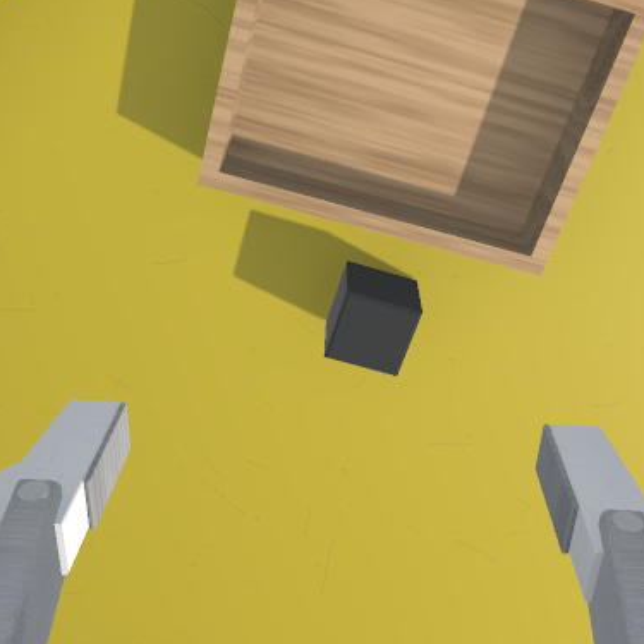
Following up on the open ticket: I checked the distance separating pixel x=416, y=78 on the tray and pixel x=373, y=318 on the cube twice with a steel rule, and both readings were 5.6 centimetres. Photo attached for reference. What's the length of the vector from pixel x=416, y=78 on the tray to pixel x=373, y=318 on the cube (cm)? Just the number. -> 5.6
